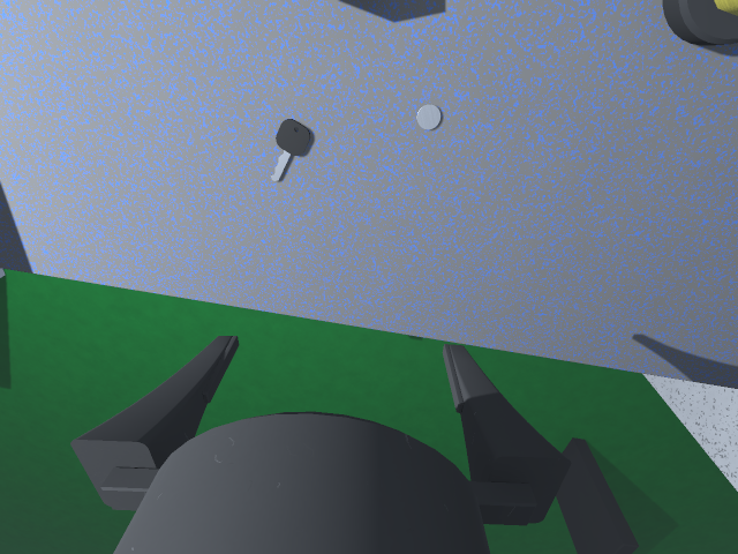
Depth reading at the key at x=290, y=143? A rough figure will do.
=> about 13 in
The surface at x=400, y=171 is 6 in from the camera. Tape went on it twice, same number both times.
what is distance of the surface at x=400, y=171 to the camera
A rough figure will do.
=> 6 in
